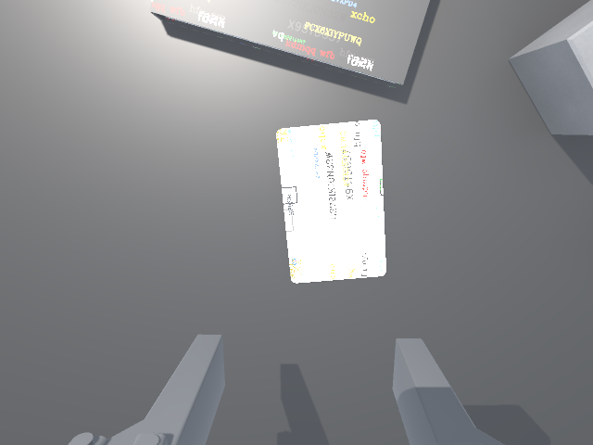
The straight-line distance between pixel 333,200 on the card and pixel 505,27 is 119 millimeters.
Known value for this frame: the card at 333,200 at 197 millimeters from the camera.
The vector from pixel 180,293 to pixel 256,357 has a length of 56 millimeters.
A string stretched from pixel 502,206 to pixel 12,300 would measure 268 millimeters.
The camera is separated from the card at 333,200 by 197 millimeters.
